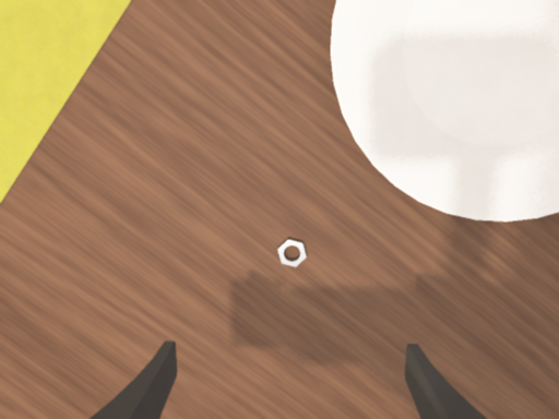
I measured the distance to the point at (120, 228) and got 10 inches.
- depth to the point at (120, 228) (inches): 10
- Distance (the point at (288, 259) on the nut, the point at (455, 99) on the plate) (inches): 5
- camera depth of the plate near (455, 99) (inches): 9
